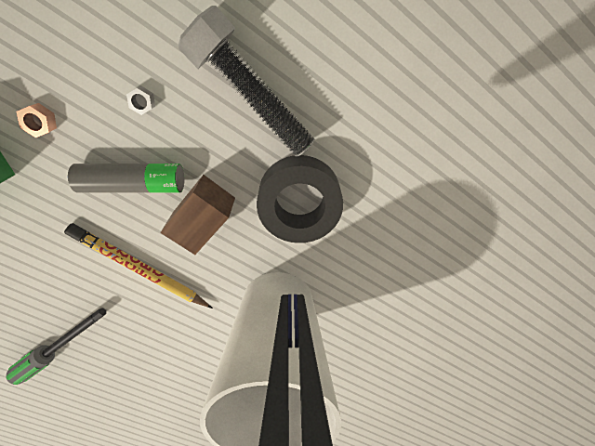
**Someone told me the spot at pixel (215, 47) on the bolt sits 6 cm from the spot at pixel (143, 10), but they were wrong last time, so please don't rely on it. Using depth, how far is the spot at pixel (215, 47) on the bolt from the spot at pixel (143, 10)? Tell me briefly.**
~4.8 cm

